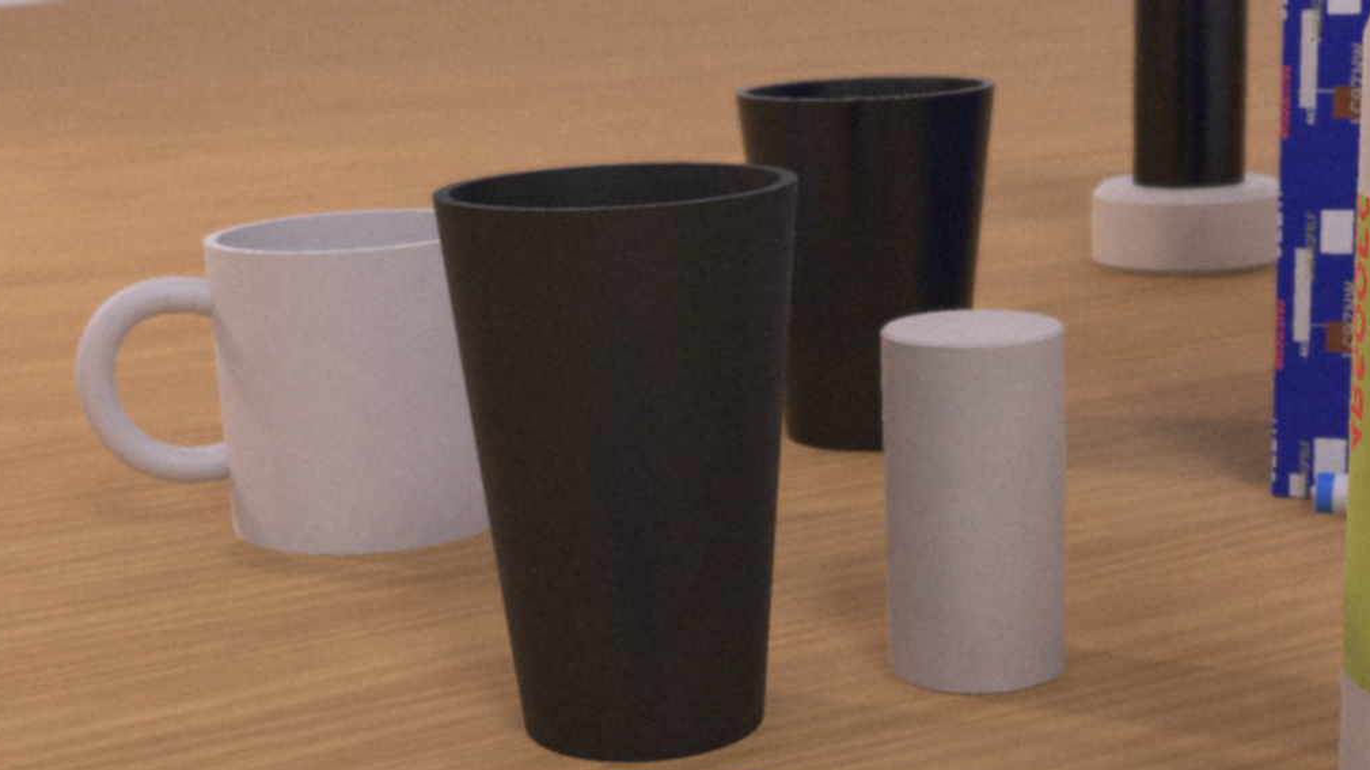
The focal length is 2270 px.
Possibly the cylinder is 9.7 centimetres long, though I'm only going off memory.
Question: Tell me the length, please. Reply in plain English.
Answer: Estimated 8 centimetres.

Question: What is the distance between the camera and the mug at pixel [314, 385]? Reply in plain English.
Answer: 58.1 centimetres or so.

